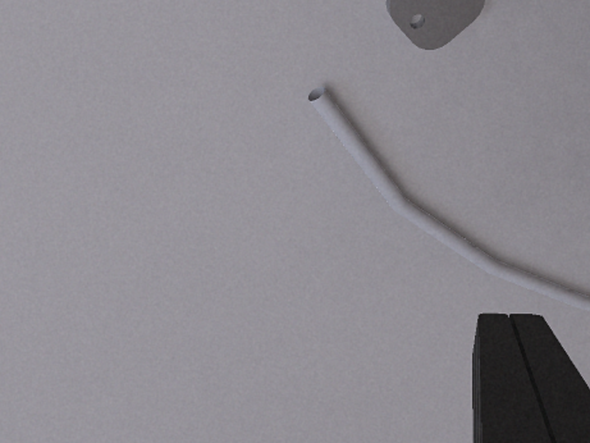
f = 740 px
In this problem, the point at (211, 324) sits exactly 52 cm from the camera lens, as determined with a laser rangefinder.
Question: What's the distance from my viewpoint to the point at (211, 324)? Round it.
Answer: 52 cm

